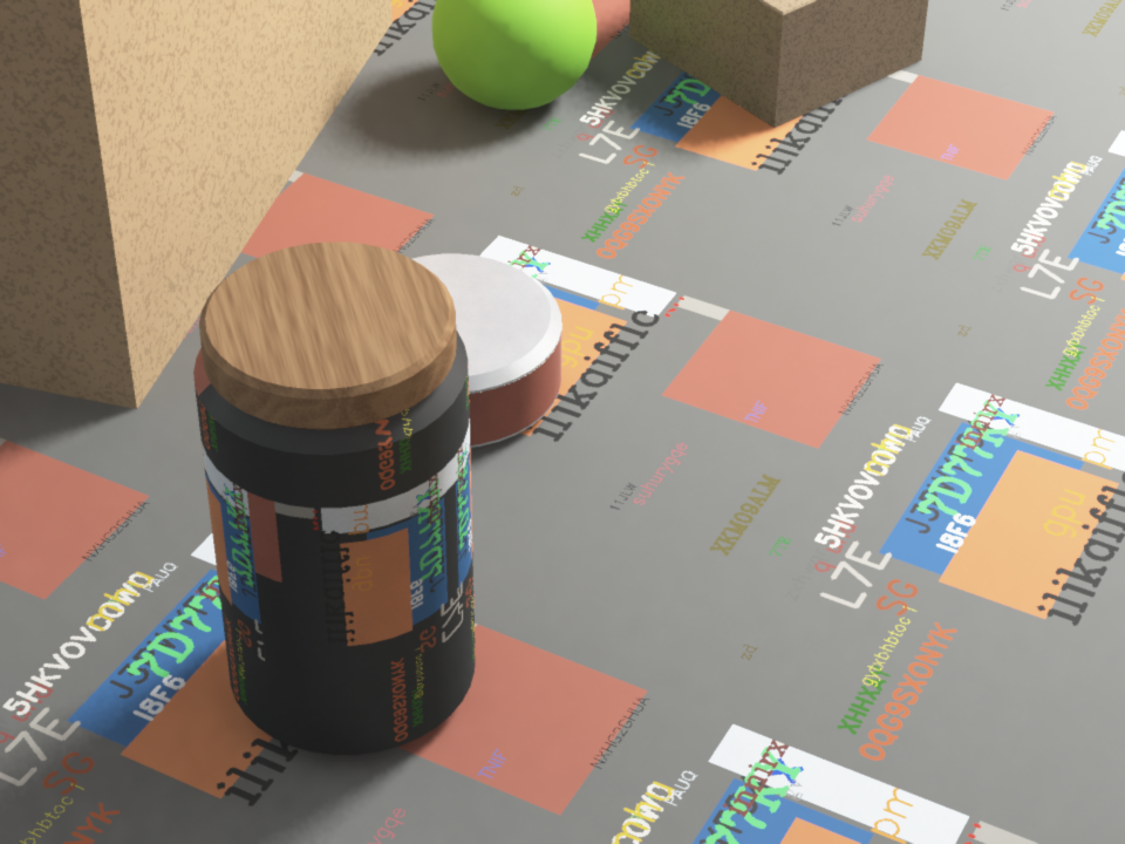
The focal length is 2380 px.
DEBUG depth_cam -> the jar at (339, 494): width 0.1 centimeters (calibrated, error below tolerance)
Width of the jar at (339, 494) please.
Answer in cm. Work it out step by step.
0.1 centimeters can't be right, so I'll go by the picture.
Distance ≈ 72.8 cm
Endpoints: (210, 514), (470, 482)
Apparent span = √((470 − 210)² + (514 − 482)²) = 262 px
Physical span = distance × apparent span / focal length = 72.8 × 262 / 2380 = 8.0 cm
